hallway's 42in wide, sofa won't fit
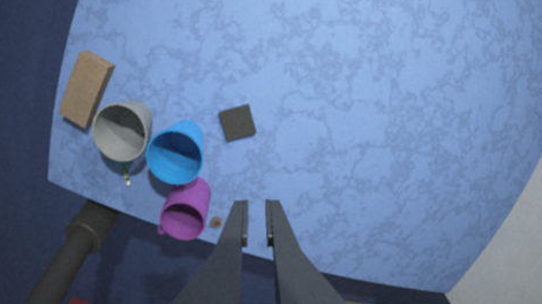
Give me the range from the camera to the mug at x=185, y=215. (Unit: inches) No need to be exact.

20in.

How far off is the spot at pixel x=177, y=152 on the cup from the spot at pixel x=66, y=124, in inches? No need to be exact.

9in.

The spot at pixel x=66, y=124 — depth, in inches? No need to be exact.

18in.

